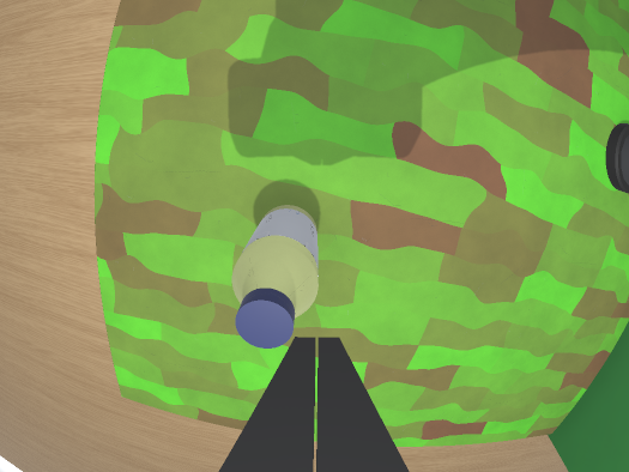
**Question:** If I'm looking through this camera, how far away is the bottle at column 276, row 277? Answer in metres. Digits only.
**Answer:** 0.169

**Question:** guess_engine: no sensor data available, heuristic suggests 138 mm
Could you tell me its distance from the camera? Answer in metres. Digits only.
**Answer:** 0.169

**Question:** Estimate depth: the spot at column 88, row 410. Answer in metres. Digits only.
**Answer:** 1.392

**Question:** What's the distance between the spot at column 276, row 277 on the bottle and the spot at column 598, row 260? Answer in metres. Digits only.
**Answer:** 0.43

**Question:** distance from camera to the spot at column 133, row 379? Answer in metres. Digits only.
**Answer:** 0.363

